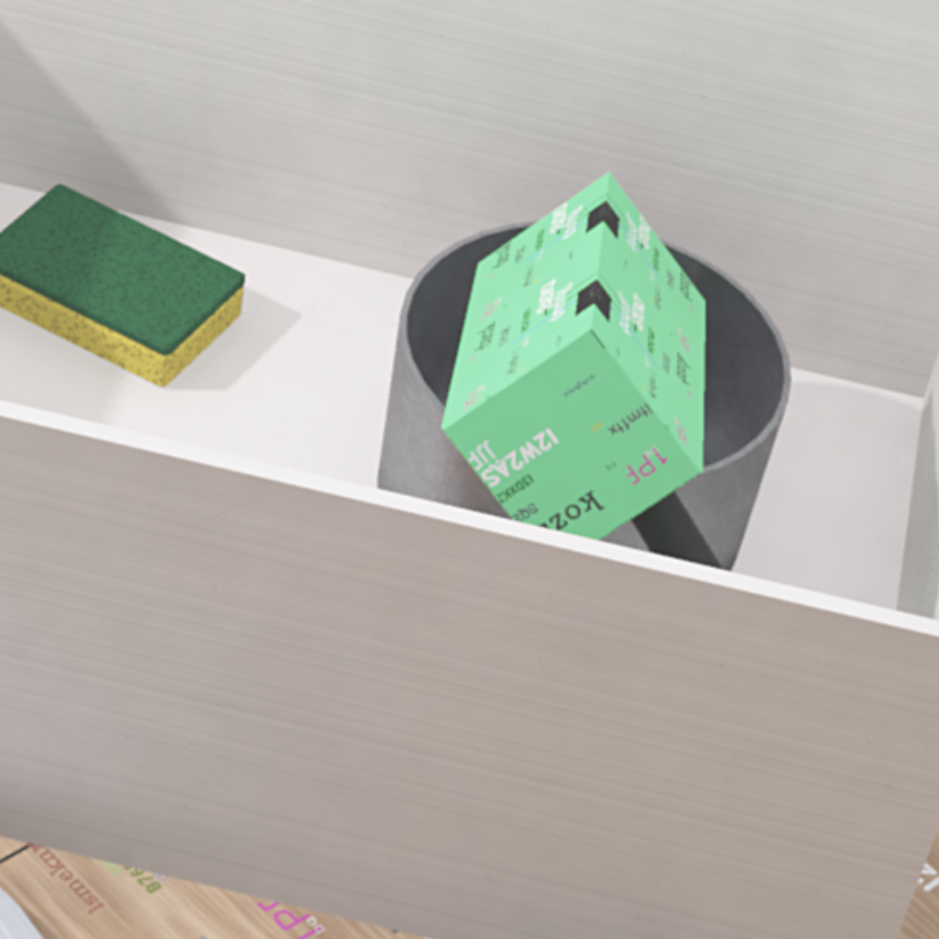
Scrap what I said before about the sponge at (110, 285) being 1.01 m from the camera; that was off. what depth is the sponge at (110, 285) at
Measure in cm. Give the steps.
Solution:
Actual size ≈ 11.0 cm
Edges: (4, 231), (216, 337)
Apparent size = √((216 − 4)² + (337 − 231)²) = 237 px
Focal length ≈ 3350 px
Distance from the camera = focal length × actual size ÷ apparent size = 3350 × 11.0 ÷ 237 = 155.5 cm
